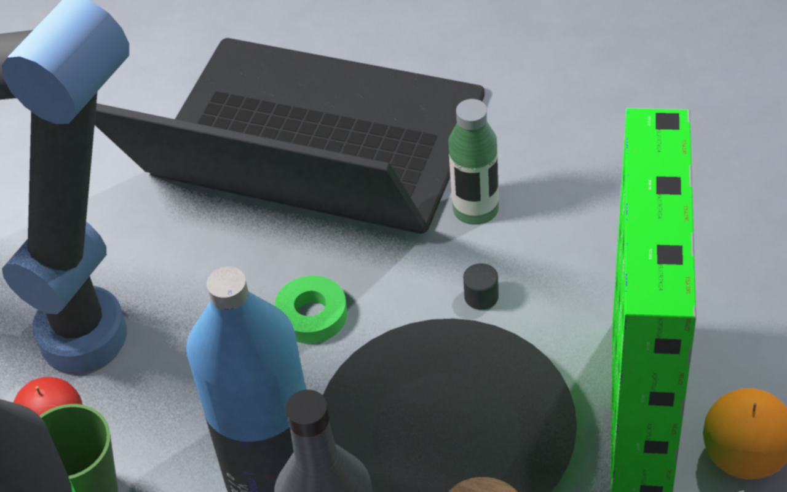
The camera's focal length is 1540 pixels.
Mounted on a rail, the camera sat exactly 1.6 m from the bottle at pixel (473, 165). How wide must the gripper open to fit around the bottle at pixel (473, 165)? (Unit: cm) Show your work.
Depth = 160.0 cm, as given
Opposite edges: (450, 162), (497, 161)
Span in the image = sqrt((497 - 450)**2 + (162 - 161)**2) = 47 px
Physical span = depth * span in the image / focal length = 160.0 * 47 / 1540 = 4.9 cm
